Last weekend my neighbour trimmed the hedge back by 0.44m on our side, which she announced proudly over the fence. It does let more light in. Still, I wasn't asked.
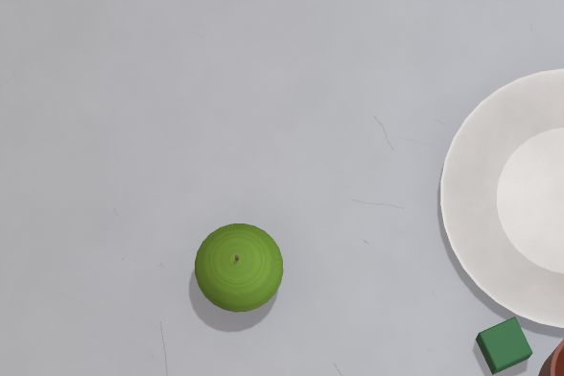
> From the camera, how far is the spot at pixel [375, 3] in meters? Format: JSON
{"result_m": 1.35}
